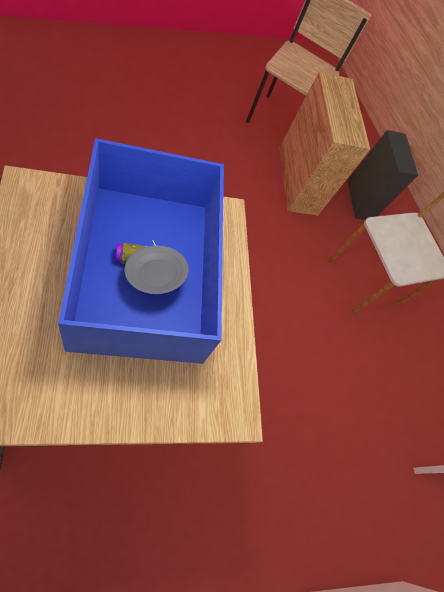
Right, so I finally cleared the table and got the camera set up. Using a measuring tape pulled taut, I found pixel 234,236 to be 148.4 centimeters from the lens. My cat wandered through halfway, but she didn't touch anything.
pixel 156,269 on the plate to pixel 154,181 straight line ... 33.1 centimeters
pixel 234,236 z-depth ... 148.4 centimeters
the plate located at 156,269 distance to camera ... 125.6 centimeters
